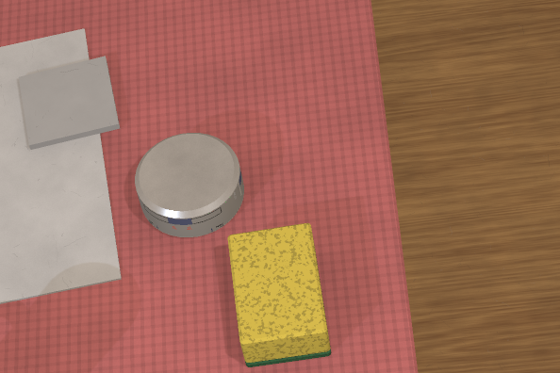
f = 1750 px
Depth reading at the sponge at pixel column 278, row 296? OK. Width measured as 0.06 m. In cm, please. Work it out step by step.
Physical span ≈ 6.0 cm (given)
Opposite edges: (234, 302), (320, 289)
Span in the image = √((320 − 234)² + (302 − 289)²) = 87 px
Depth = focal length × physical span / span in the image = 1750 × 6.0 / 87 = 120.7 cm
